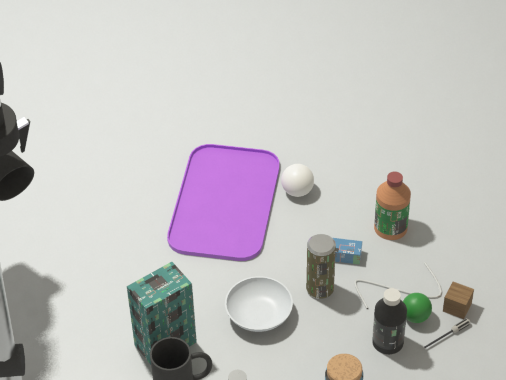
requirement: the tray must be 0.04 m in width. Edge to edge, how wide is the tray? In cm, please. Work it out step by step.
Depth: about 275.5 cm
Edge pixels: (179, 192), (269, 212)
Size in the image = sqrt((269 - 179)^2 + (212 - 192)^2) = 92 px
Focal length: about 1360 px
Actual size = depth * size in the image / focal length = 275.5 * 92 / 1360 = 18.6 cm
